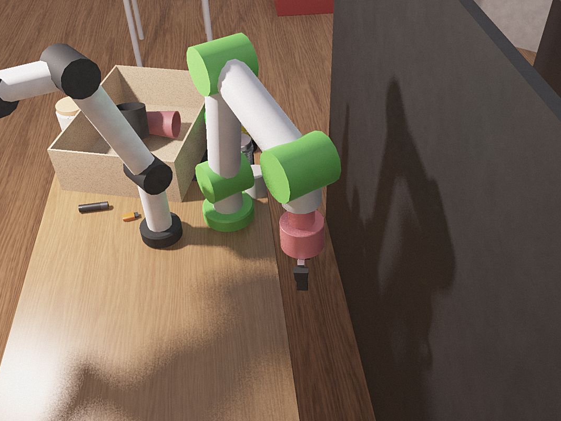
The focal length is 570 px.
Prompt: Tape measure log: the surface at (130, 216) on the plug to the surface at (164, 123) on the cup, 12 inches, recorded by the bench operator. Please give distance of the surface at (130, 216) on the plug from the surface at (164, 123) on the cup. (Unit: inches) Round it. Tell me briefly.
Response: Straight line: 12 inches.

